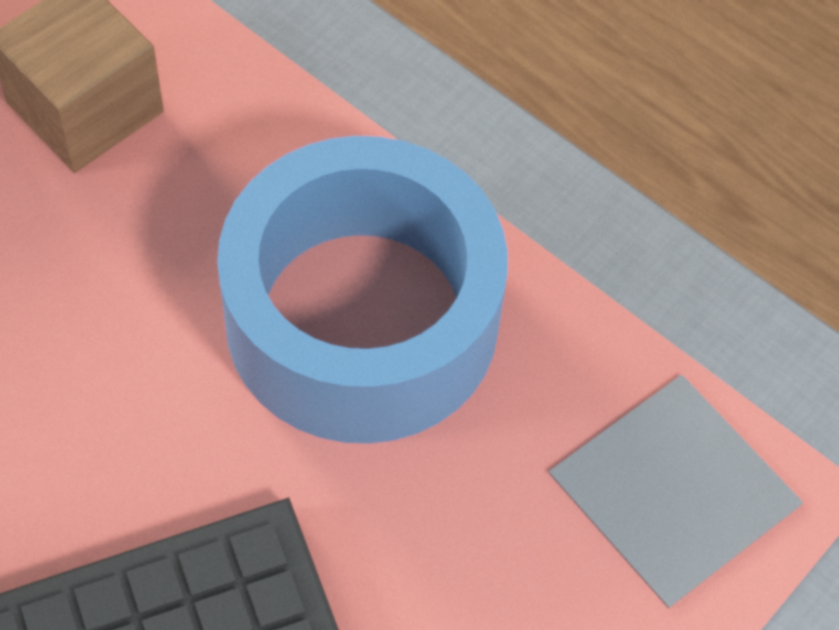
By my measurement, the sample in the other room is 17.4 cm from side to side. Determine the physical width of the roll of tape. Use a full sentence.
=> The true width of the roll of tape is 10.2 cm.
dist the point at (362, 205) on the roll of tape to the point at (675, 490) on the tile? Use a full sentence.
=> From the point at (362, 205) on the roll of tape to the point at (675, 490) on the tile it is 16.1 cm.
